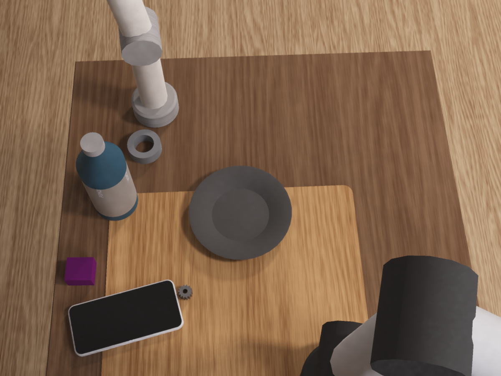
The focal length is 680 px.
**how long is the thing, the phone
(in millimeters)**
155

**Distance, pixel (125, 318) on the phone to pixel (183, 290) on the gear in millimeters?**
91

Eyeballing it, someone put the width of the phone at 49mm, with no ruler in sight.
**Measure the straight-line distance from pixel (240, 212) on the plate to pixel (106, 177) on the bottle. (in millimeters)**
220

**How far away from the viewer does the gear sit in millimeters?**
985

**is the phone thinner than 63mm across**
no

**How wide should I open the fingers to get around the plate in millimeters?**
155

